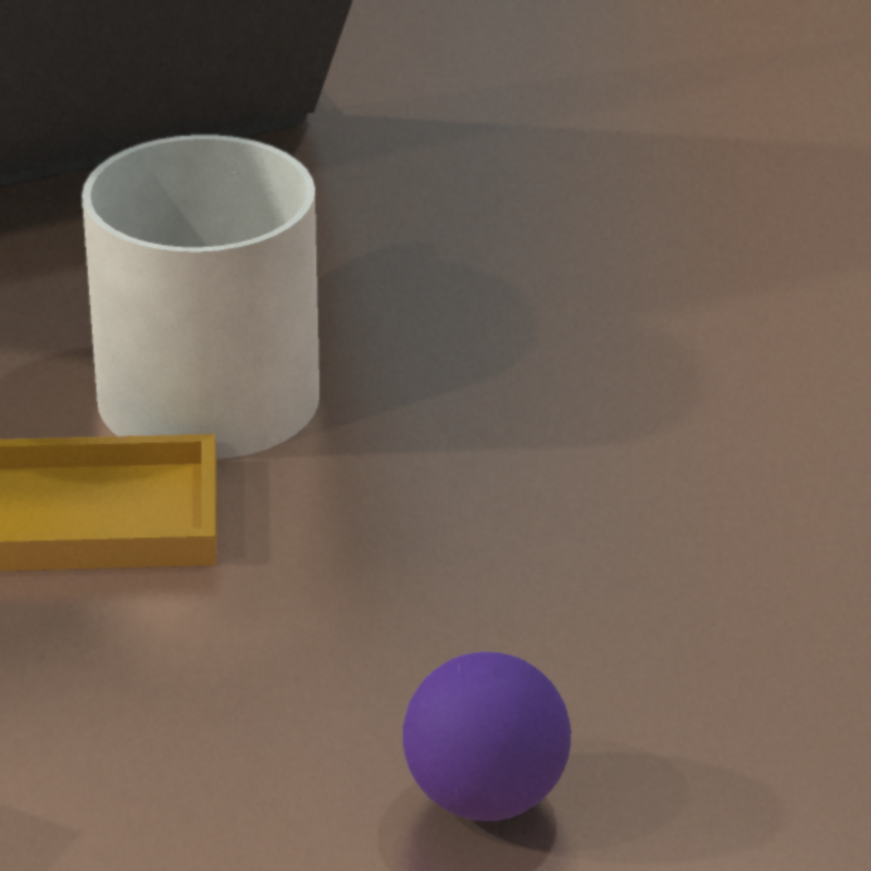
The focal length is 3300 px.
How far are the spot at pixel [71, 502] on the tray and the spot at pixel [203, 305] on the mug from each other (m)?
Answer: 0.091 meters
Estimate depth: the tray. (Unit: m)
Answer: 1.257 meters
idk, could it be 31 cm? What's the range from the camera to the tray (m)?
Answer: 1.257 meters
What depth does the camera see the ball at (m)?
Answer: 1.081 meters
